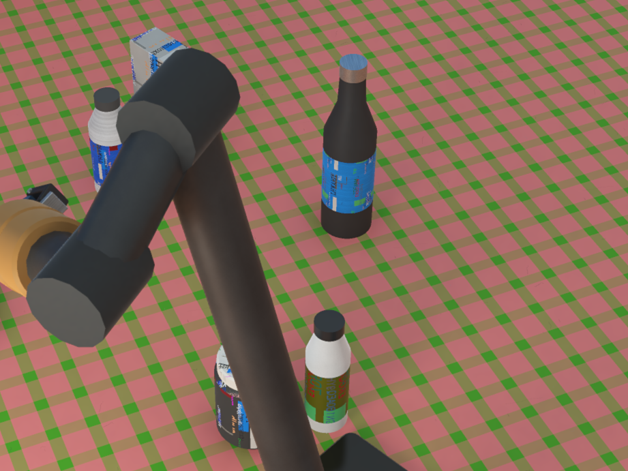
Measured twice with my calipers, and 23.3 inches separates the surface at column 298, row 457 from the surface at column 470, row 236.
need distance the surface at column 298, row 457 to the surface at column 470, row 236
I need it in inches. 23.3 inches
